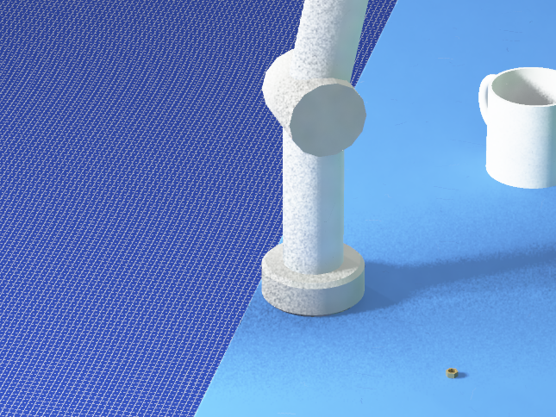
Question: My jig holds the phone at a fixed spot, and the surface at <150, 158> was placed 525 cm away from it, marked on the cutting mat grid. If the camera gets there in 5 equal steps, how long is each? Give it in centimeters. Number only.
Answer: 105

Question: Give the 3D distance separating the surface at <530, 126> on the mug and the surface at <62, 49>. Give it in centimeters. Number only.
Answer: 209

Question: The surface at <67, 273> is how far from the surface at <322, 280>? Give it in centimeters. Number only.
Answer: 163

